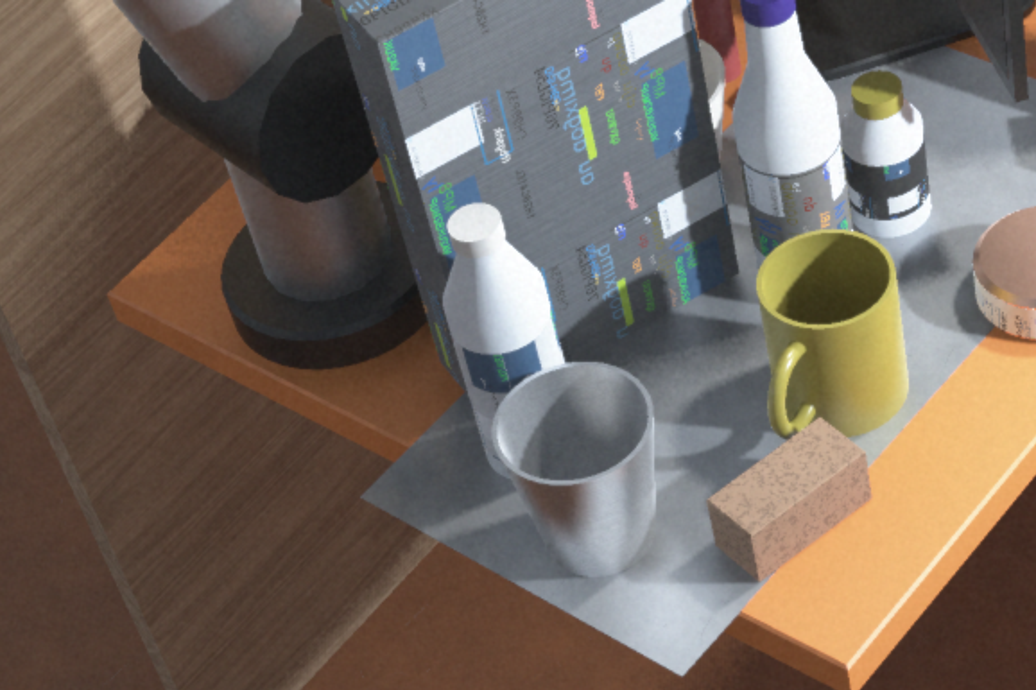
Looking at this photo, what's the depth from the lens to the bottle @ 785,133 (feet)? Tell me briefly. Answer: The camera depth at the bottle @ 785,133 is 5.2 ft.
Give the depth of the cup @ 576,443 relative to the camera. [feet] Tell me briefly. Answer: The camera is separated from the cup @ 576,443 by 5.2 ft.
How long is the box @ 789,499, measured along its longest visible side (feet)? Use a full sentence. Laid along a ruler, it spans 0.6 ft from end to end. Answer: The true length of the box @ 789,499, not its pixel size, is 0.6 ft.
